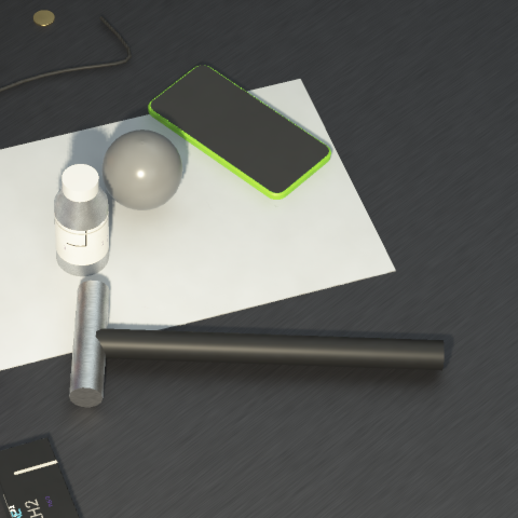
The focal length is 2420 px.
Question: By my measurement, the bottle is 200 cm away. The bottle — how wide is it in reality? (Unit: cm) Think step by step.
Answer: Distance from the camera = 200.0 cm, as given
Opposite edges: (54, 220), (108, 220)
Apparent size = 108 − 54 = 54 px
Actual size = distance from the camera × apparent size ÷ focal length = 200.0 × 54 ÷ 2420 = 4.5 cm
